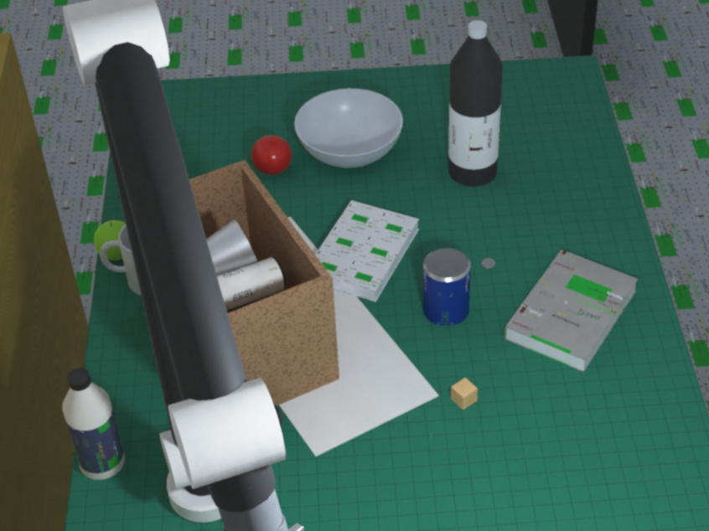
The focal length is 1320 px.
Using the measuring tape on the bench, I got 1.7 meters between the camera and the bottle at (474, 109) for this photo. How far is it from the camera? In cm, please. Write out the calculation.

Depth: about 170.0 cm (your figure)
No estimate is needed, so the answer is 170.0 cm.
